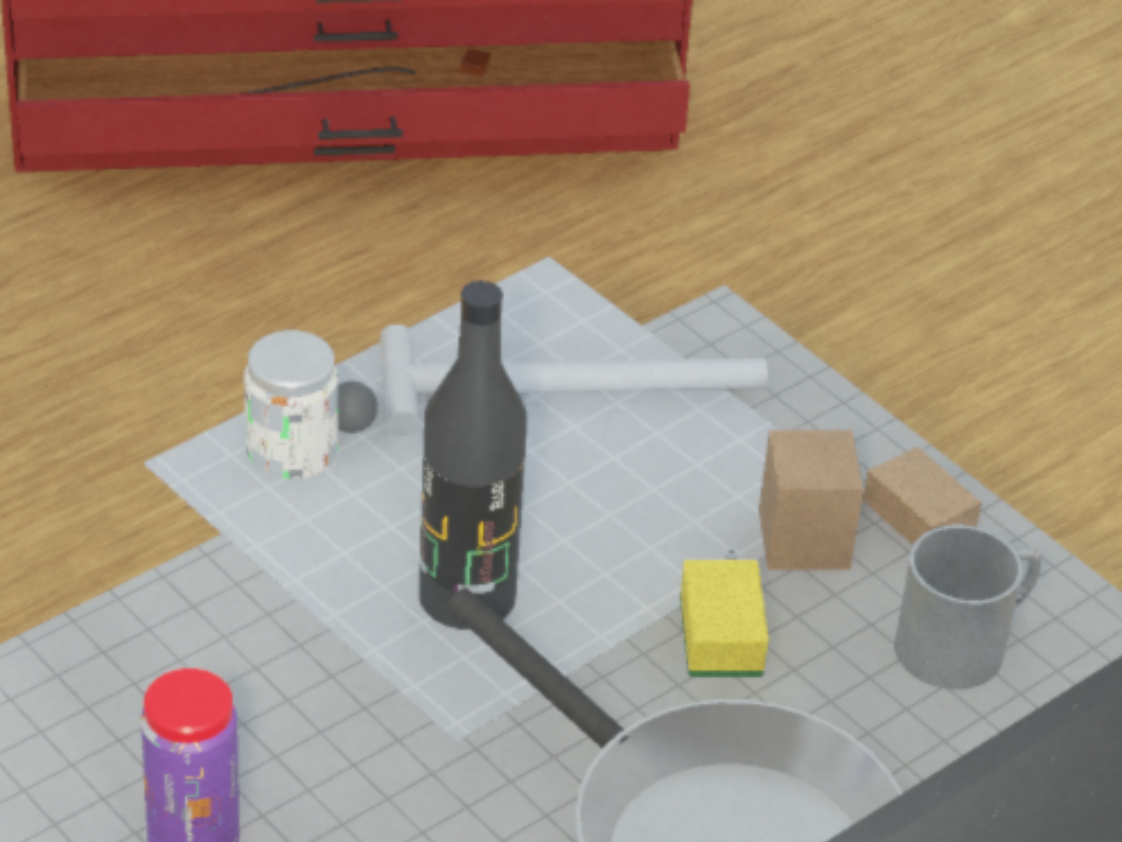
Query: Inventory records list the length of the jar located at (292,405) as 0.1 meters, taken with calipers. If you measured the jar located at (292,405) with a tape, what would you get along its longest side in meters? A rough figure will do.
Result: Using the given value, 0.1 meters.
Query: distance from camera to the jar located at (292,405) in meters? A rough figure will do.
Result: The depth is 2.1 meters.
